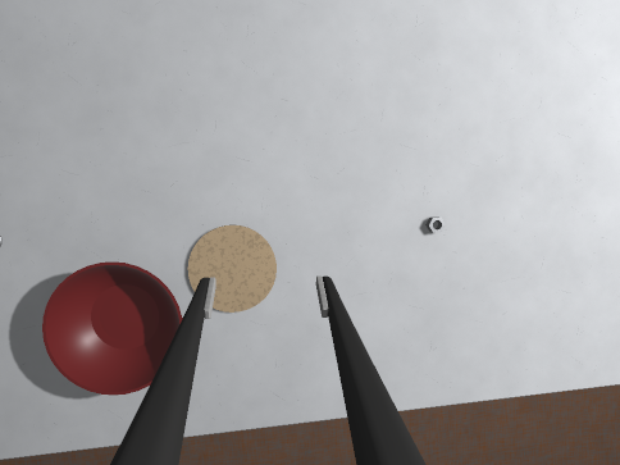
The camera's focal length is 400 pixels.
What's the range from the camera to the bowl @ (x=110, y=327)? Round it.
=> approximately 40 centimeters
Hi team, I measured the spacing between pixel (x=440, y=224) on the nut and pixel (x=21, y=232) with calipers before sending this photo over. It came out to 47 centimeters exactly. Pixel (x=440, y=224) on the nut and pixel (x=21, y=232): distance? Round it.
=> 47 centimeters
